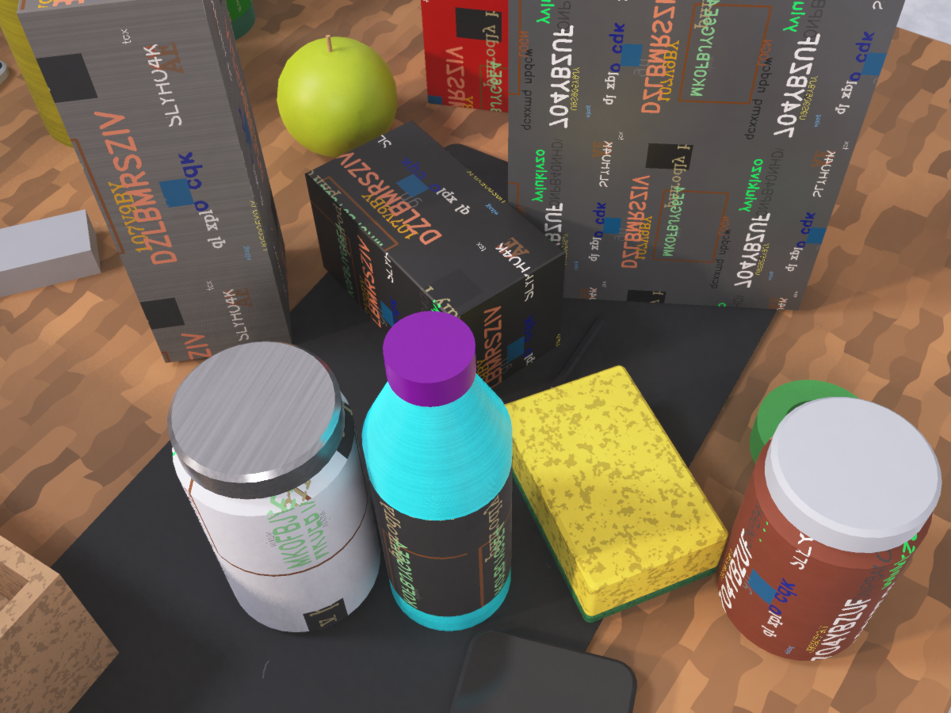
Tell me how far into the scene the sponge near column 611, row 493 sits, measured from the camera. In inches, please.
about 17.4 in

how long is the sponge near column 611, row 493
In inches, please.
about 4.1 in

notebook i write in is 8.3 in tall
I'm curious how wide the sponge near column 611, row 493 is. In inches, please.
about 2.8 in

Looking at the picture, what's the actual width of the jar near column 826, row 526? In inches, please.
about 2.5 in

